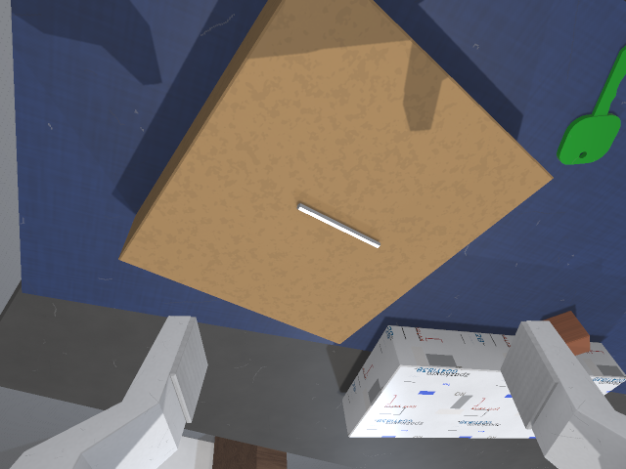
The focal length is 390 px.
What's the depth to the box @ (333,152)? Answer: approx. 6.1 inches
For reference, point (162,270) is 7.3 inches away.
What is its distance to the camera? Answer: 7.3 inches
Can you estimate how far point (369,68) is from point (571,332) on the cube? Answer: approx. 10.6 inches
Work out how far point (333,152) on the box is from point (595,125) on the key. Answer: approx. 5.5 inches
